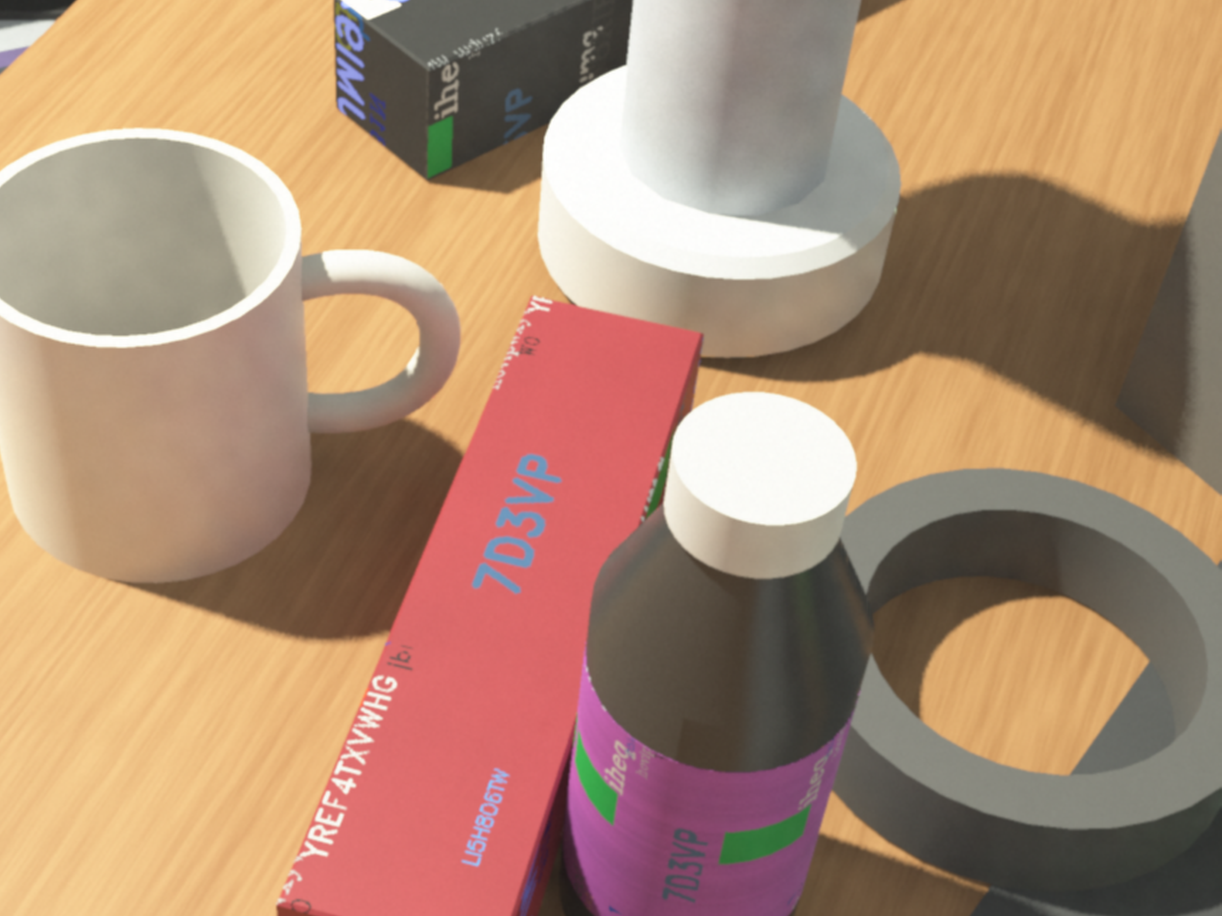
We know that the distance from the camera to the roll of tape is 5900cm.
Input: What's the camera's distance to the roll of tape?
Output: I think there's been a mix-up: it looks like 47cm, not 5900cm.
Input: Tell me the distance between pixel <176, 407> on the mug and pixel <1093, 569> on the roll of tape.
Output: About 21.7cm apart.
